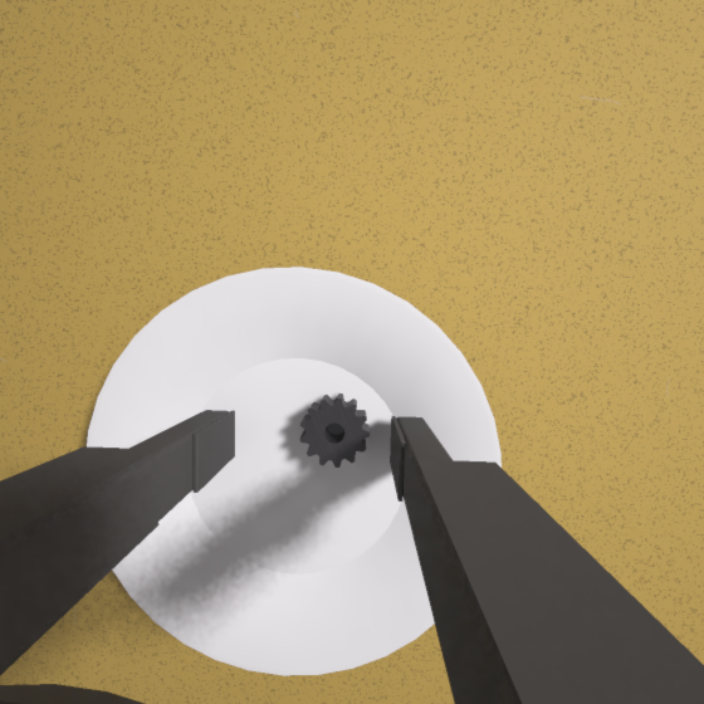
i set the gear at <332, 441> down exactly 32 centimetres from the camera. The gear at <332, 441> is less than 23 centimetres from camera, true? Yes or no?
no

